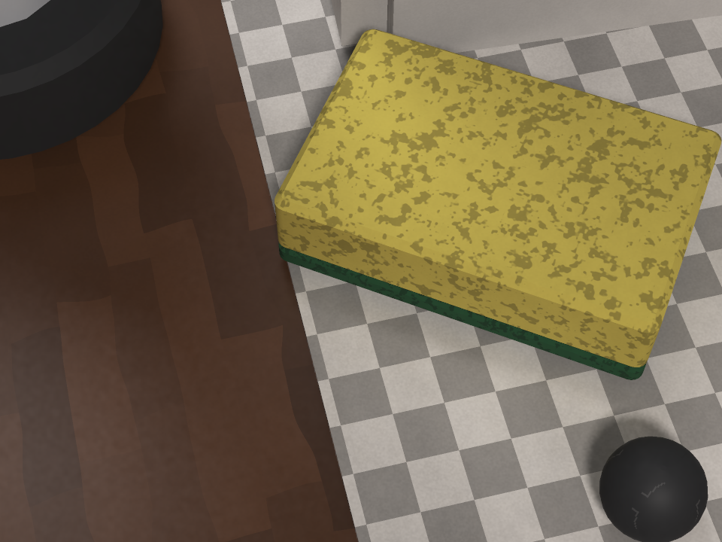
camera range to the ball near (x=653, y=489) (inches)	12
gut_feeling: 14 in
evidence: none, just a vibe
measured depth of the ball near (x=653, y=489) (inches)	12
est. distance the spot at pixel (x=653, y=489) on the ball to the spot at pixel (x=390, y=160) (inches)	4
